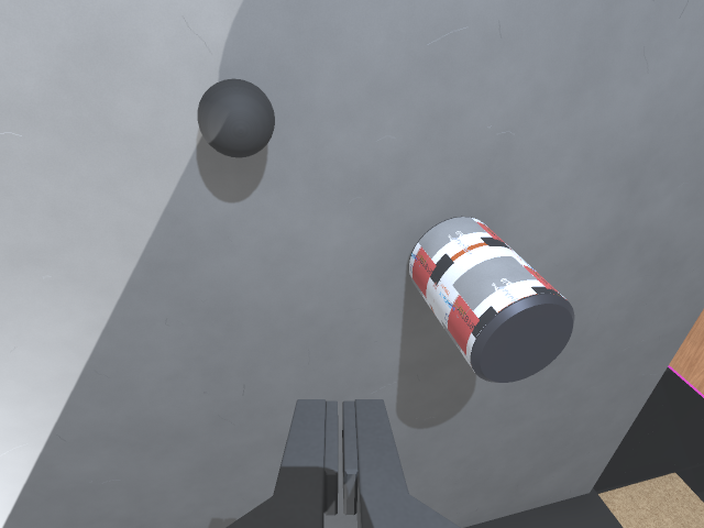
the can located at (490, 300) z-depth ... 0.291 meters
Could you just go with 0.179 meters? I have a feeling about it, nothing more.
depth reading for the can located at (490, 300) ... 0.291 meters
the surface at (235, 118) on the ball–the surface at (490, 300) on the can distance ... 0.18 meters
